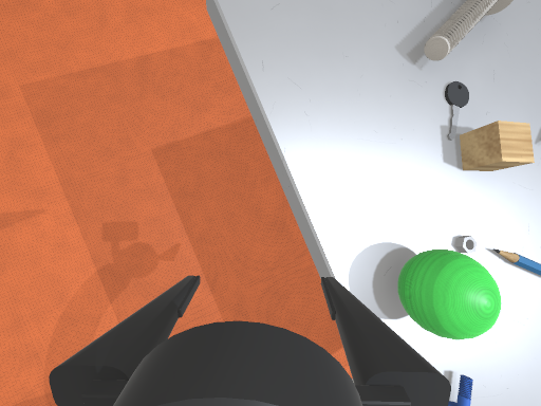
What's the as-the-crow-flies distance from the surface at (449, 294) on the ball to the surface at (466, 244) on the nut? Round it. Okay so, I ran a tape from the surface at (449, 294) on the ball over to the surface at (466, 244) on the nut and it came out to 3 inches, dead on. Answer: 3 inches
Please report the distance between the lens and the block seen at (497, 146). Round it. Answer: 6 inches
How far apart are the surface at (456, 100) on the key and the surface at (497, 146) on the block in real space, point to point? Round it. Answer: 2 inches
